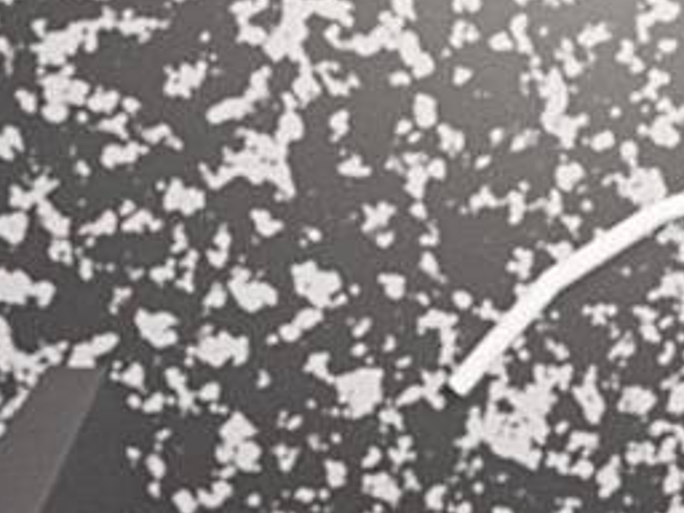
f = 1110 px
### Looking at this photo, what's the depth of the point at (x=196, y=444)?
Close to 28.8 centimetres.

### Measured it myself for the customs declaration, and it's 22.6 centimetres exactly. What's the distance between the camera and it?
It's 22.6 centimetres, as stated.

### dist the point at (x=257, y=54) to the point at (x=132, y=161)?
I get 3.2 centimetres.

